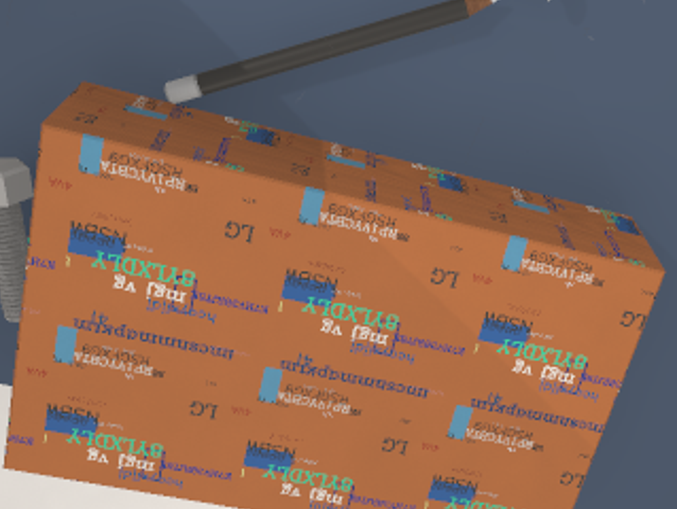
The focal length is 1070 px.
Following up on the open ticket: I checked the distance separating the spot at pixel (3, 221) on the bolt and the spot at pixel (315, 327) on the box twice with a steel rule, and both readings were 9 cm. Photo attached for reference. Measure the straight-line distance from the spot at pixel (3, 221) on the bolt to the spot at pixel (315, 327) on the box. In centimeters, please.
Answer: 9
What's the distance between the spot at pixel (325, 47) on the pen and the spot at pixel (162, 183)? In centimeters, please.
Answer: 6
